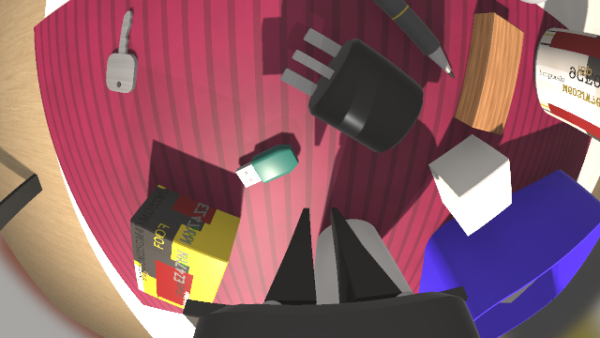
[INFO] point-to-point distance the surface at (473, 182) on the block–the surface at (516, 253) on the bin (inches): 3
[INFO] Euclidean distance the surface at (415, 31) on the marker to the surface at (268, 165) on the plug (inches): 4
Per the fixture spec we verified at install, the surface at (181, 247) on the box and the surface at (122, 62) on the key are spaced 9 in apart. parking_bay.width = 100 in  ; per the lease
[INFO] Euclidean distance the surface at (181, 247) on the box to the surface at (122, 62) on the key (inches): 9
